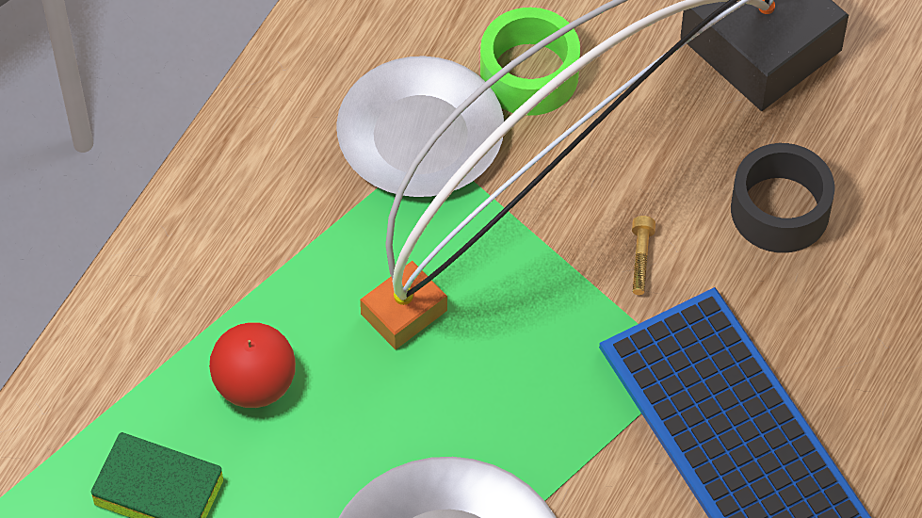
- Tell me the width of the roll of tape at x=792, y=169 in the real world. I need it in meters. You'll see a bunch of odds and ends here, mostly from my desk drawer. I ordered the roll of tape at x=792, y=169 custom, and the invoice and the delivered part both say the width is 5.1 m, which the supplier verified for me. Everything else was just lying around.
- It looks closer to 0.1 m, so I'd double-check that 5.1 m.
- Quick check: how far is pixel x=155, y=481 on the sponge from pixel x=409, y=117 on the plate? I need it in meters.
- about 0.48 m
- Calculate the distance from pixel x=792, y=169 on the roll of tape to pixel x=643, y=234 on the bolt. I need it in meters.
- about 0.17 m
